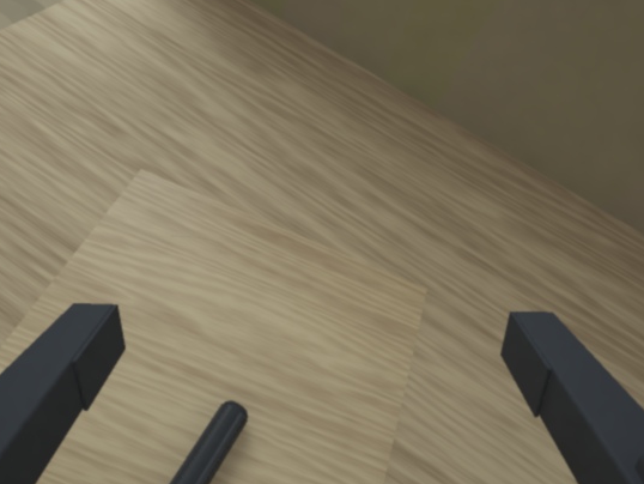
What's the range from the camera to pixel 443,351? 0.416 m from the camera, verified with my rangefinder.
0.416 m
